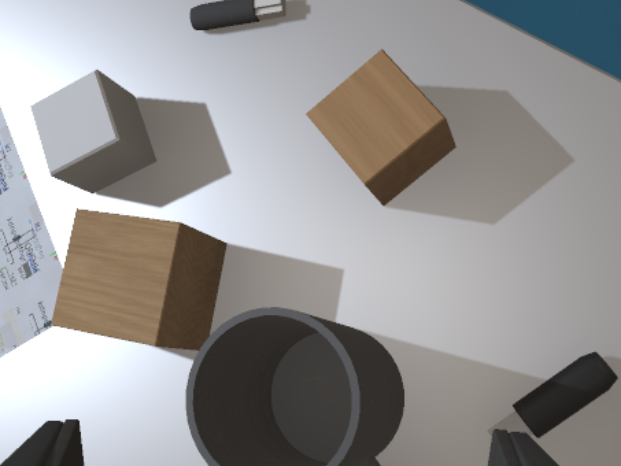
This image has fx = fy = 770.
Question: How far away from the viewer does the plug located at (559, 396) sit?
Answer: Somewhere near 32.8 cm.

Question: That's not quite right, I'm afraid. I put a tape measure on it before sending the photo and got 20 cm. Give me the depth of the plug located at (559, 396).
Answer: According to the information above, 20 cm.

